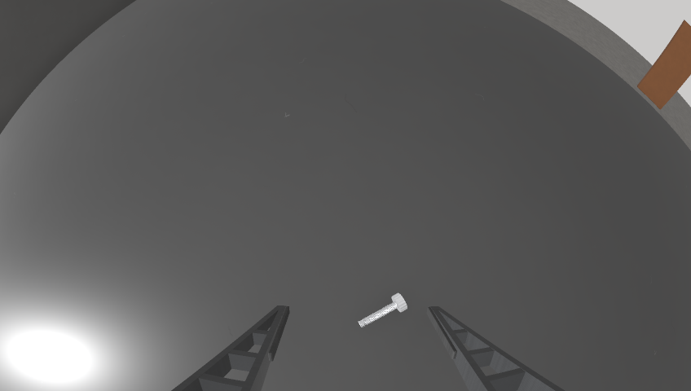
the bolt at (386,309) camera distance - 12.8 centimeters
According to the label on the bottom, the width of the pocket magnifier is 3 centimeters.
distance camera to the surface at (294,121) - 18.8 centimeters
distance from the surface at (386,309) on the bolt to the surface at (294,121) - 13.6 centimeters
